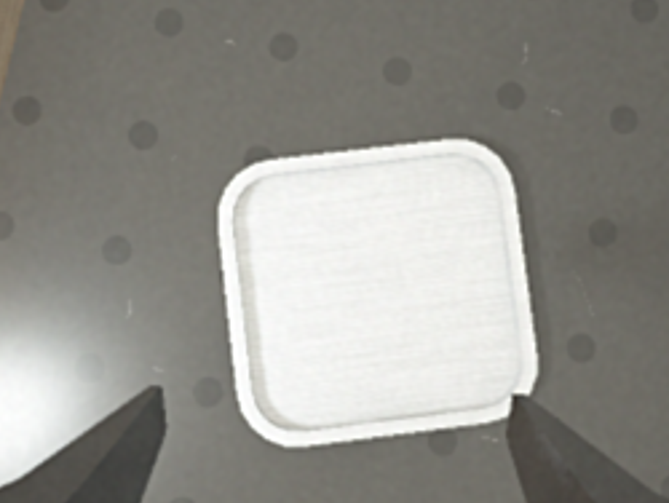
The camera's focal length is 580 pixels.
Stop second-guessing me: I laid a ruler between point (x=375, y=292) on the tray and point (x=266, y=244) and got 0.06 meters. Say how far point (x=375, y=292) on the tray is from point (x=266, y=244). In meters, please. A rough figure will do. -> 0.06 meters
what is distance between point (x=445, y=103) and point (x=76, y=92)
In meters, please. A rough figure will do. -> 0.19 meters
